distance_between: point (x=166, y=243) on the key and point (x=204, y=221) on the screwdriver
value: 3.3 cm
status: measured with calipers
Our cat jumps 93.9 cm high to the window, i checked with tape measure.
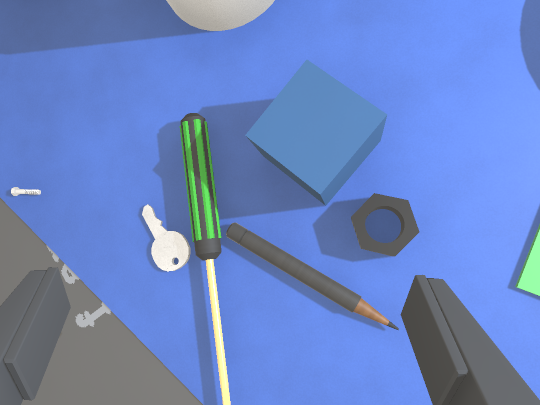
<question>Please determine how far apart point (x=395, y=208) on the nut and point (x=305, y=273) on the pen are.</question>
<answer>A straight line from point (x=395, y=208) on the nut to point (x=305, y=273) on the pen would be 5.7 cm long.</answer>
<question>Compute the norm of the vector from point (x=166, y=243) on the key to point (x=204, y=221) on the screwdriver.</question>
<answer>The 3D distance between point (x=166, y=243) on the key and point (x=204, y=221) on the screwdriver comes to 3.3 cm.</answer>
